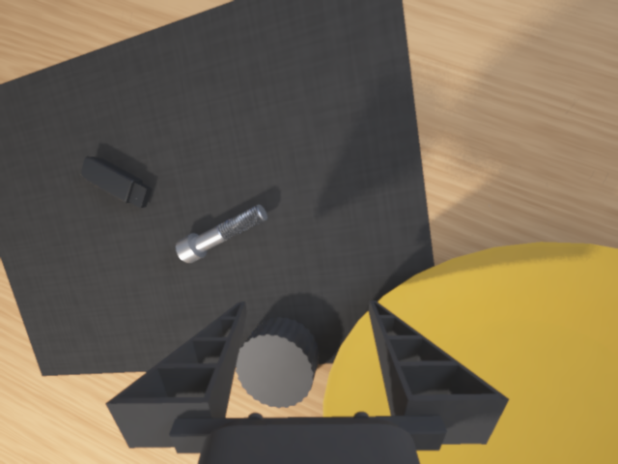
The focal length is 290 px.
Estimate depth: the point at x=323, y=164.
Looks like 185 mm.
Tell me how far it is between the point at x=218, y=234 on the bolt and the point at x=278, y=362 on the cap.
Roughly 94 mm in a straight line.
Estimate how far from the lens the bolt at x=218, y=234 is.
Estimated at 192 mm.
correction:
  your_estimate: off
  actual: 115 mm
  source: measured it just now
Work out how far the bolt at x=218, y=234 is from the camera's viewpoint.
115 mm from the camera.
